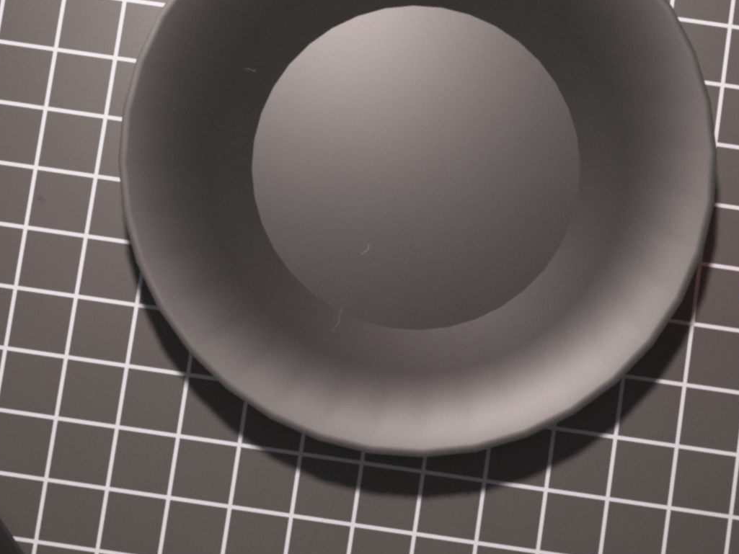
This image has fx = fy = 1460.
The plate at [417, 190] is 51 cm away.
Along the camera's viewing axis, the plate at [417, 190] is 51 cm out.
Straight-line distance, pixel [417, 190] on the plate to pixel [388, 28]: 5.9 cm.
